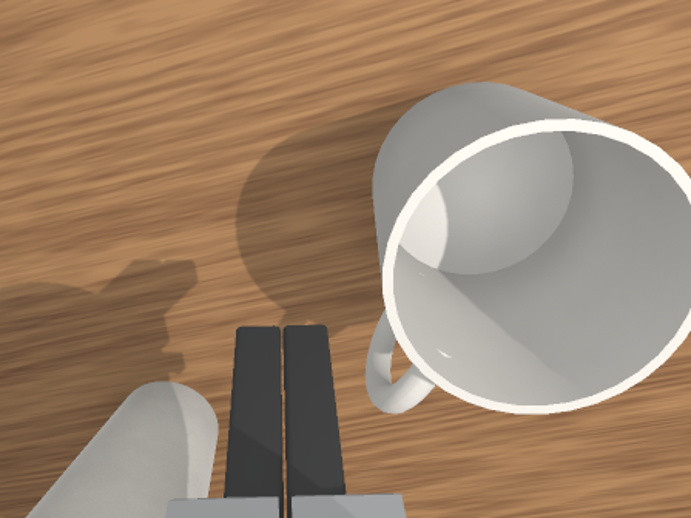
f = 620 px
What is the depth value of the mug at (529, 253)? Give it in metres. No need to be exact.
roughly 0.28 m
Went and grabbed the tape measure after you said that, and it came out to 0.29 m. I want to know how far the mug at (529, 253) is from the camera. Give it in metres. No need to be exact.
0.29 m
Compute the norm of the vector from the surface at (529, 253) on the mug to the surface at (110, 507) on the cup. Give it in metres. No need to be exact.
roughly 0.21 m
